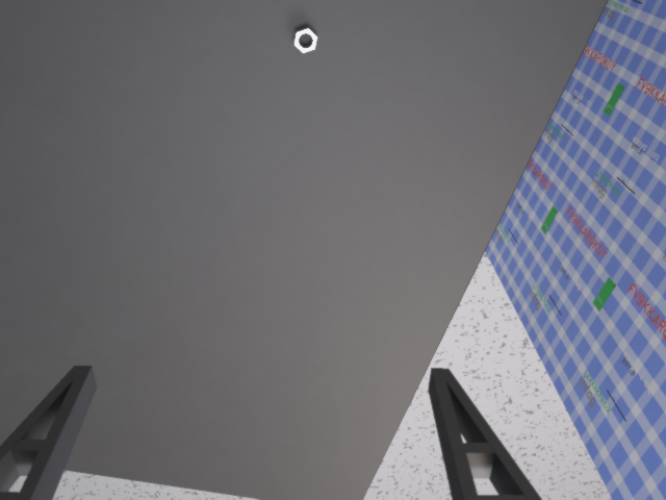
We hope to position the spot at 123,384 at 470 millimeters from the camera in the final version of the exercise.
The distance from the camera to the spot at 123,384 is 522 millimeters.
